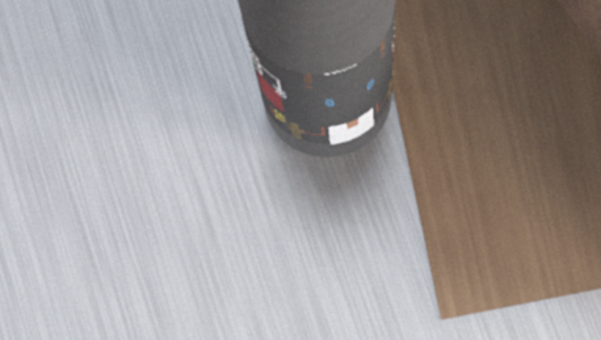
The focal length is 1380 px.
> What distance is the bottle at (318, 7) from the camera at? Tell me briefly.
The distance between the lens and the bottle at (318, 7) is 347 mm.
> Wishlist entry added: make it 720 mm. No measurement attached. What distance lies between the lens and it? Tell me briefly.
The z-distance from the camera to the bottle at (318, 7) is 347 mm.
